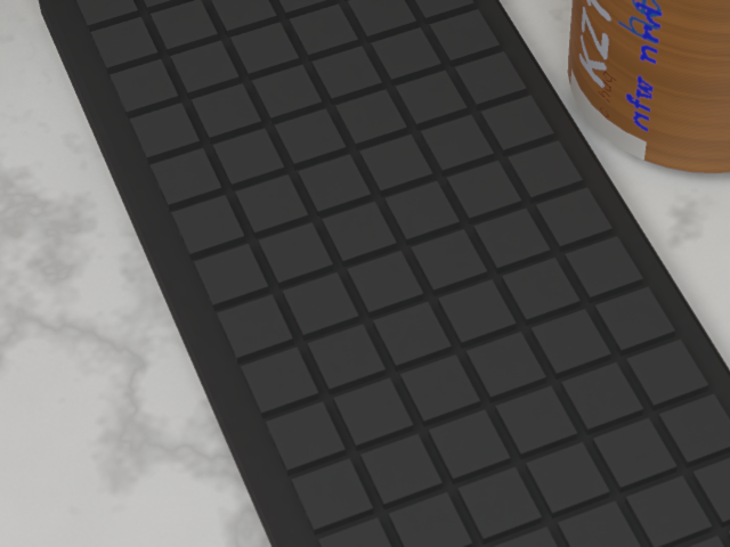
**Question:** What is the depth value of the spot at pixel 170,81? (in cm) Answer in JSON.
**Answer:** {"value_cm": 60.9}

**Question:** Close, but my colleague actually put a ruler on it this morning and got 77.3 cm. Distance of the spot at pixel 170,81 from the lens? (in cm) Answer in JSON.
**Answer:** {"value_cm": 77.3}

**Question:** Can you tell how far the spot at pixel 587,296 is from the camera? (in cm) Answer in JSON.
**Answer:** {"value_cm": 70.9}

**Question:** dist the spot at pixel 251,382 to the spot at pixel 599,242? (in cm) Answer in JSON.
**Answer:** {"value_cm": 13.5}

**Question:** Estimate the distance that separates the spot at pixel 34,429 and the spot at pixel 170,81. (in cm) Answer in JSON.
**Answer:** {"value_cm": 14.7}

